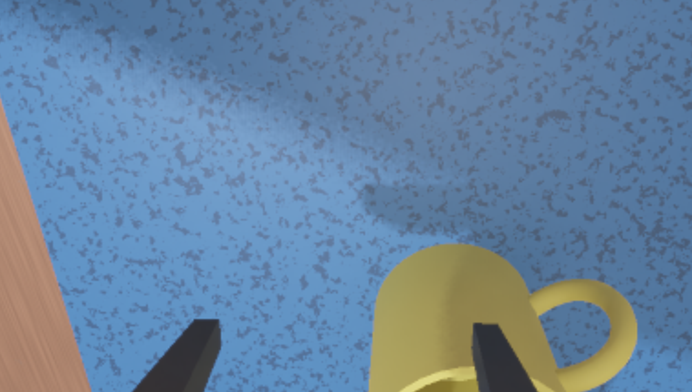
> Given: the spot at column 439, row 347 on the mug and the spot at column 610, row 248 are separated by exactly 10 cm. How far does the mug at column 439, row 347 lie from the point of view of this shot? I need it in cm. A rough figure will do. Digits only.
19
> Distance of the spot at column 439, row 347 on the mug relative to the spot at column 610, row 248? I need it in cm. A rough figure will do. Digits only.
10
